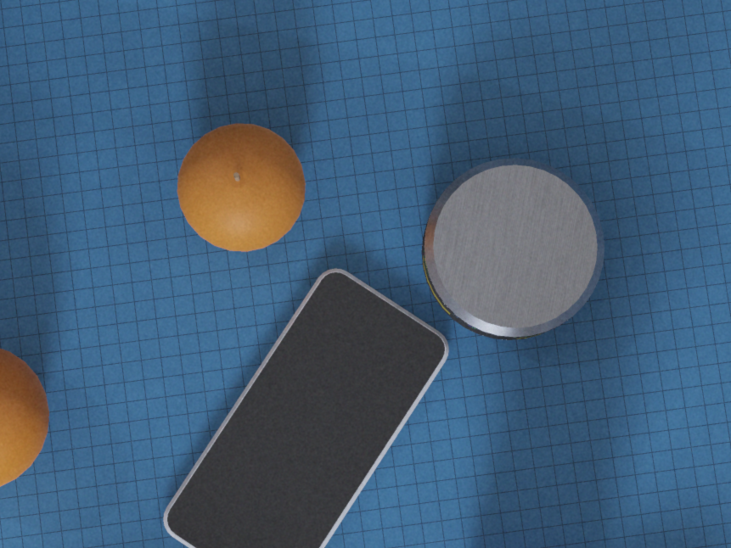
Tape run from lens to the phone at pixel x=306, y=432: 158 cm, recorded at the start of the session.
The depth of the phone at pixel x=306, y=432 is 158 cm.
